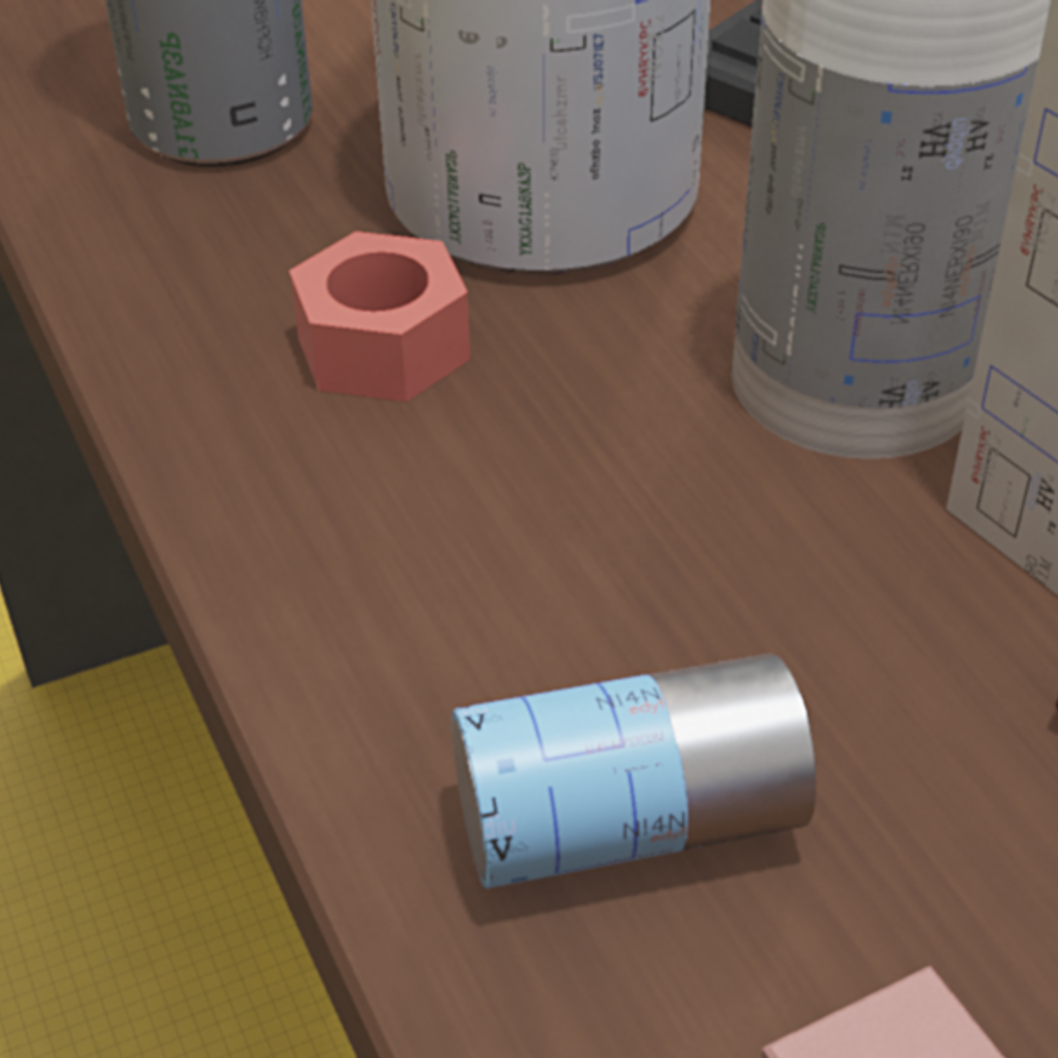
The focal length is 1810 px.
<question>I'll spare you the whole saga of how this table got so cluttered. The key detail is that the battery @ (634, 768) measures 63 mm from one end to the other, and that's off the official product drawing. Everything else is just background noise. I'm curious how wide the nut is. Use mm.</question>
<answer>41</answer>
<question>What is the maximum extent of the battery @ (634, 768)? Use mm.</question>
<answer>63</answer>
